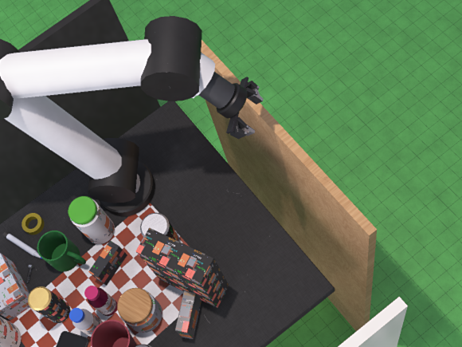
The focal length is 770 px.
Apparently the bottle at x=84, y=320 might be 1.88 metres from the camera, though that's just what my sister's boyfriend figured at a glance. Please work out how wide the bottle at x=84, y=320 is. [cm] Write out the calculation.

Distance from the camera ≈ 166.2 cm
Opposite edges: (77, 328), (89, 311)
Size in the image = √((89 - 77)² + (328 - 311)²) = 21 px
True size = distance from the camera × size in the image / focal length = 166.2 × 21 / 770 = 4.5 cm
